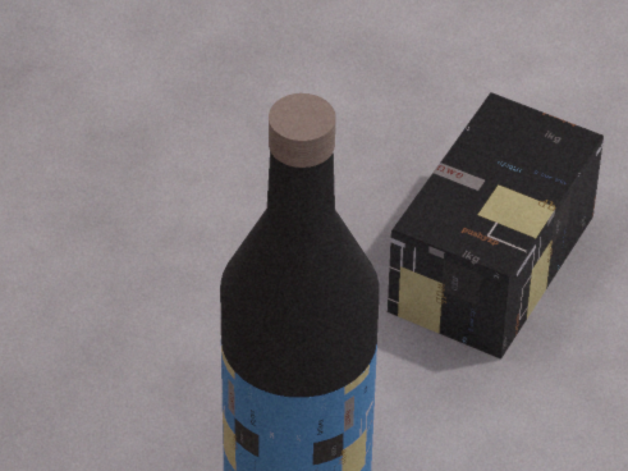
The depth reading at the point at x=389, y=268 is 1.5 m.
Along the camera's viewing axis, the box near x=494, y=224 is 1.5 m out.
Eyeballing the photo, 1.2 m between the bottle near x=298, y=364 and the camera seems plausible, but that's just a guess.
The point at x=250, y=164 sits 1.6 m from the camera.
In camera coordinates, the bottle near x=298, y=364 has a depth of 1.3 m.
